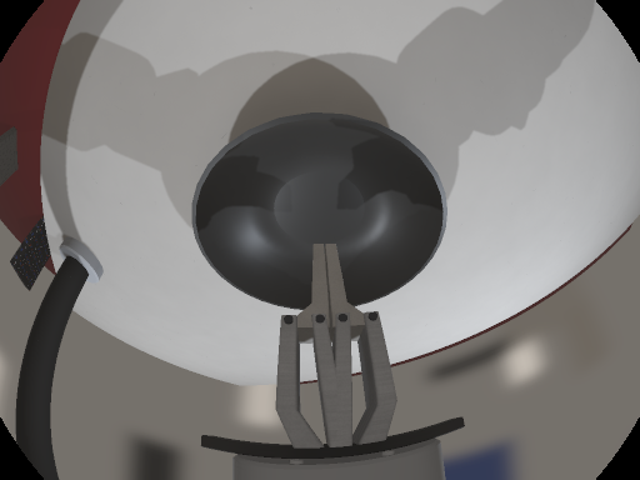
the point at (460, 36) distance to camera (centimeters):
8
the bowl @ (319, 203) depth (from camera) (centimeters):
16.8
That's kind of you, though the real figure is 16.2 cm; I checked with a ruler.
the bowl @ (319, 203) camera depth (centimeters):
16.2
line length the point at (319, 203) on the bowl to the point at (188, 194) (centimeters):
10.4
